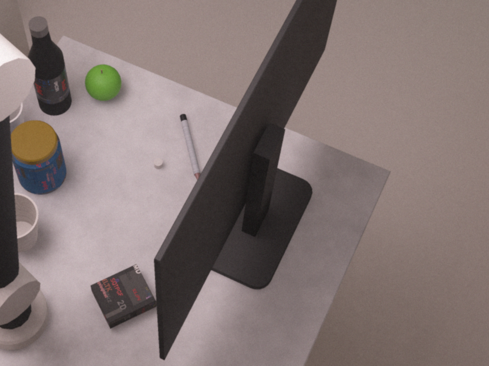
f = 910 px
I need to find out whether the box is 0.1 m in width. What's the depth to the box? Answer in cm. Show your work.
True size ~ 8.3 cm
Edges: (99, 307), (146, 284)
Size in pixels = sqrt((146 - 99)**2 + (307 - 284)**2) = 52 px
Distance = focal length * true size / size in pixels = 910 * 8.3 / 52 = 145.3 cm
